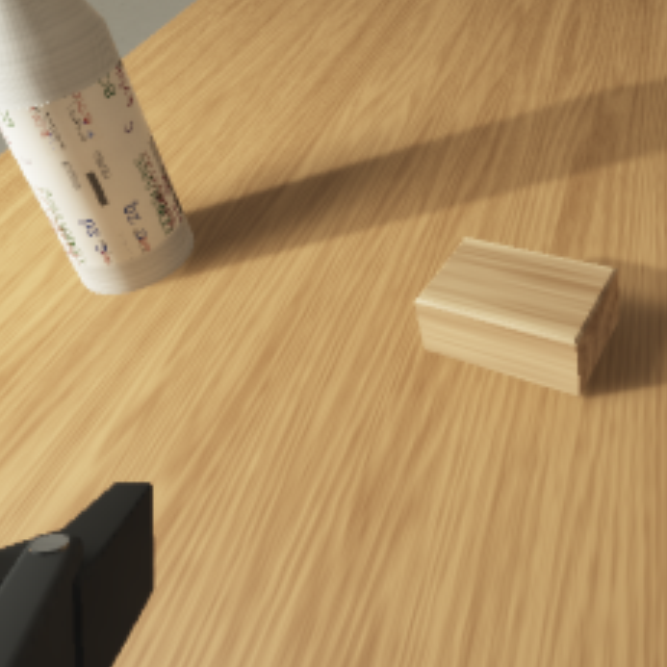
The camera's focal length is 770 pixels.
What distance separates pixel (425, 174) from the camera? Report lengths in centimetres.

32.7

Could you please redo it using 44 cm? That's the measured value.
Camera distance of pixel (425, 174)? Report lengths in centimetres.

44

